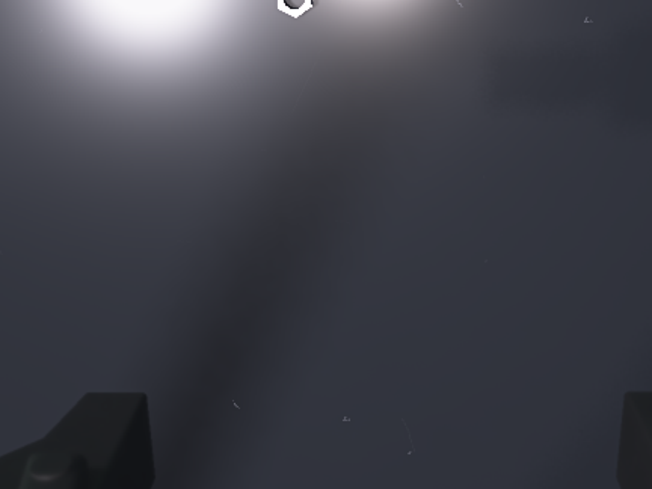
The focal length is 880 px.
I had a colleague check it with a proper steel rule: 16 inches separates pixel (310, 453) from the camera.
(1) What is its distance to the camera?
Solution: 16 inches
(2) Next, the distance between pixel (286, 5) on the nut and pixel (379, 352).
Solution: Roughly 6 inches
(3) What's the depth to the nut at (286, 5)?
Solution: Roughly 13 inches
